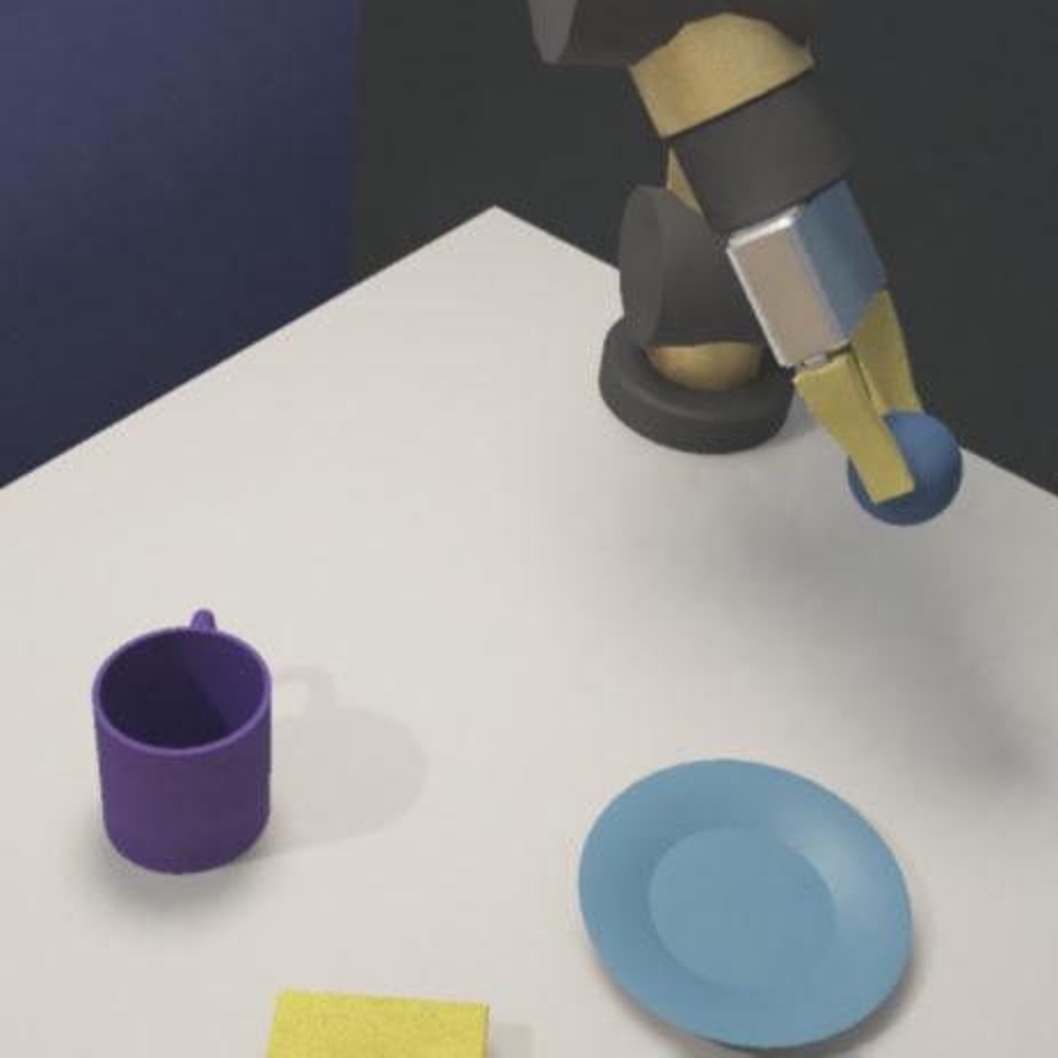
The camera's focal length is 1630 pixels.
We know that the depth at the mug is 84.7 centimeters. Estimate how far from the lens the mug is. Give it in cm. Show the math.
Distance from the camera ≈ 84.7 cm, as given
There's nothing to calculate: the depth is 84.7 cm.
